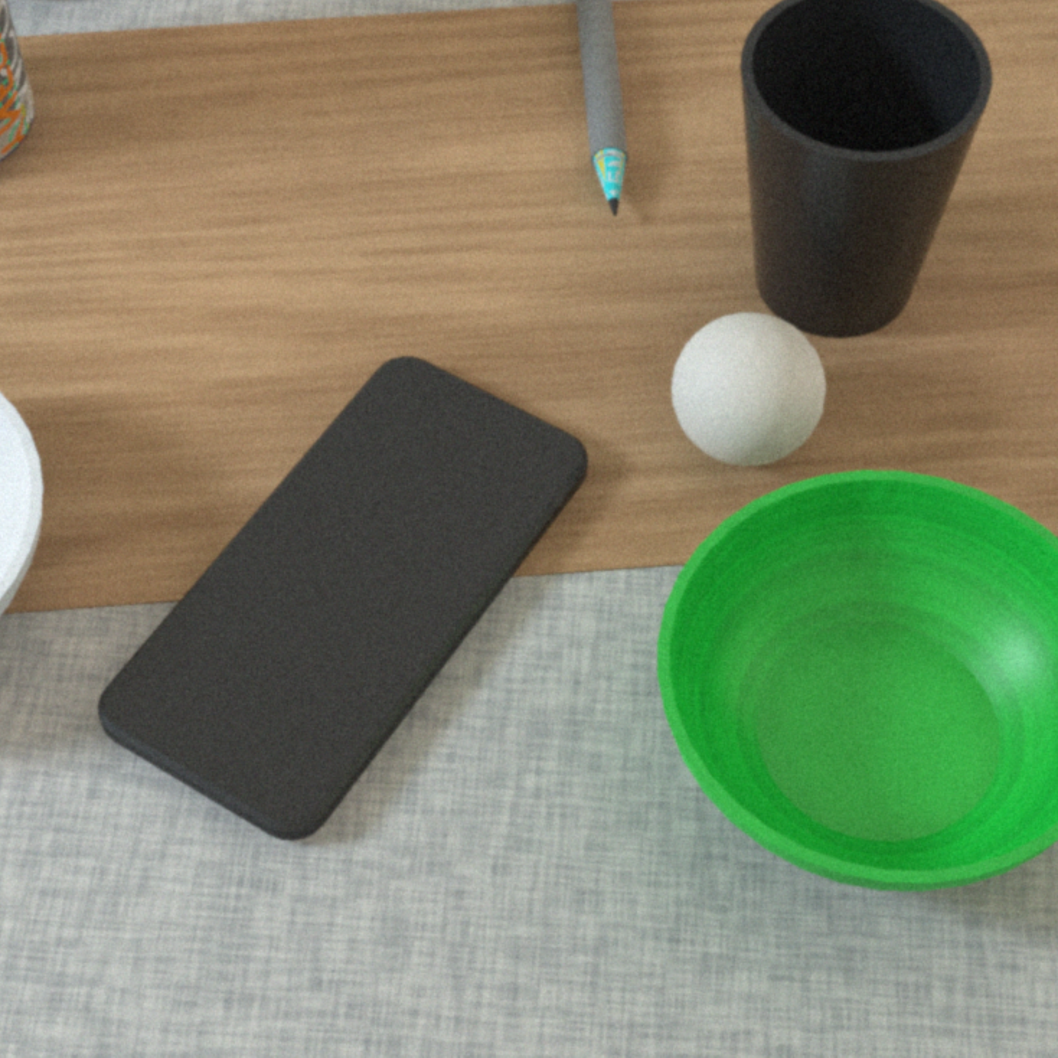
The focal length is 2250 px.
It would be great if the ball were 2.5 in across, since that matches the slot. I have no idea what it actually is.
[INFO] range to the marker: 27.4 in.
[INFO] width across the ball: 1.6 in.
